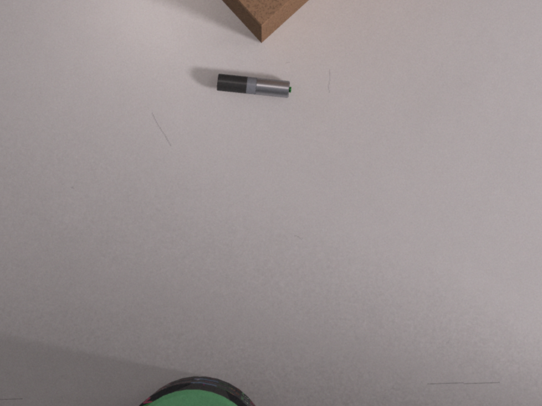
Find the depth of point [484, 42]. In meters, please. 1.32 metres
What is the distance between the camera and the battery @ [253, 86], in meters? 1.31 metres
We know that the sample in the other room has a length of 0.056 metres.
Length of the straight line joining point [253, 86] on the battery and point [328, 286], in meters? 0.13 metres
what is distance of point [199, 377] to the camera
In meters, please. 1.28 metres
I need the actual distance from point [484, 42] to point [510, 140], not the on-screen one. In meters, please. 0.06 metres
